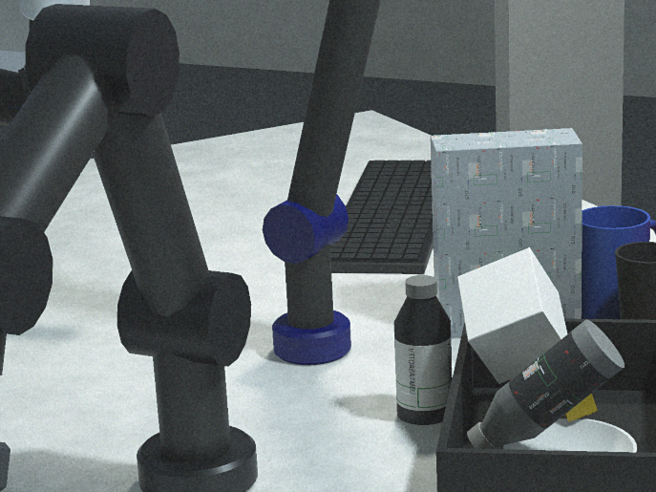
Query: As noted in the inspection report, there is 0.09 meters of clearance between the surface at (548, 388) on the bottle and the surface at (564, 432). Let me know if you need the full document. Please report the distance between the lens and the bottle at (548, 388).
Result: 1.16 meters
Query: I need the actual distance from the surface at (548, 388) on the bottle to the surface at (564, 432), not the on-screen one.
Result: 0.09 meters
